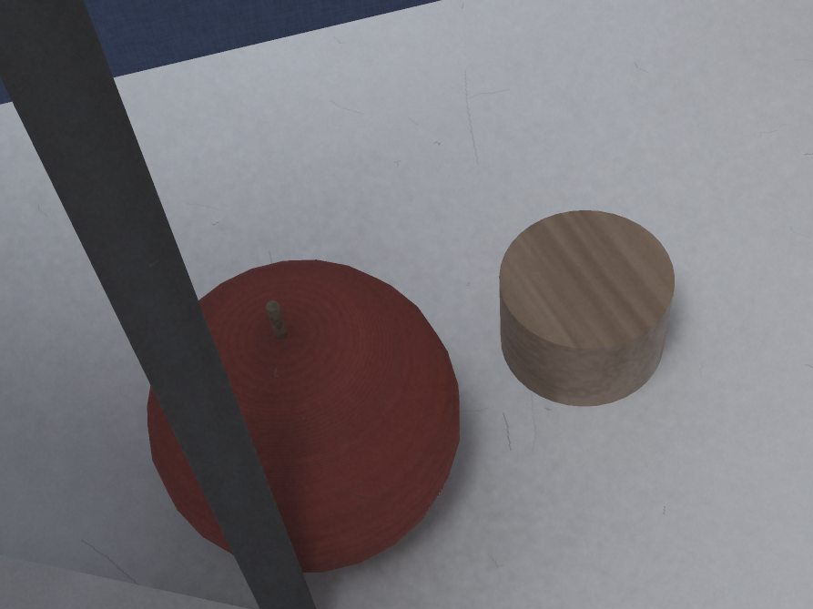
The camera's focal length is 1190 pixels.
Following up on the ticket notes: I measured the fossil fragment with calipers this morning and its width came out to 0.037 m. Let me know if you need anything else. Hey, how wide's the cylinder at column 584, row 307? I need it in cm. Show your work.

Depth ≈ 28.2 cm
Edge pixels: (500, 308), (670, 308)
Span in pixels = 670 - 500 = 170 px
True span = depth · span in pixels / focal length = 28.2 · 170 / 1190 = 4.0 cm
